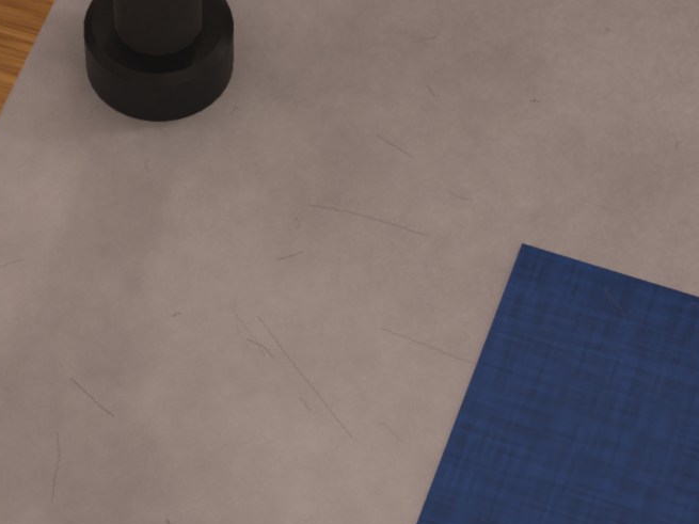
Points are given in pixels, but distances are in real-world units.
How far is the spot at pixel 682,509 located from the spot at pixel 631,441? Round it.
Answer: 4cm
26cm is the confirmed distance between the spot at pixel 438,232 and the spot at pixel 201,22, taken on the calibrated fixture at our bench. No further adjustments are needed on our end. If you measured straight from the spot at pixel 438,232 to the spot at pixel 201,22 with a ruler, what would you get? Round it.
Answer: 26cm
